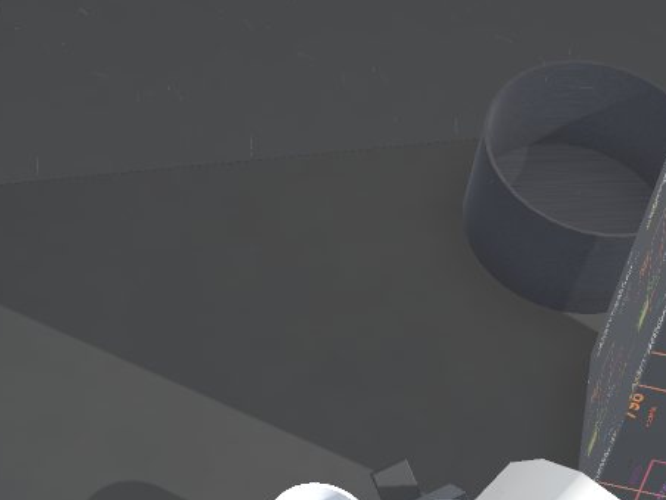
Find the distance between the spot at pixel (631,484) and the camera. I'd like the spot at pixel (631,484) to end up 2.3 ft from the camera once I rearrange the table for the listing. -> 6.8 ft
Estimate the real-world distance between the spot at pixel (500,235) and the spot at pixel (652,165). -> 0.5 ft
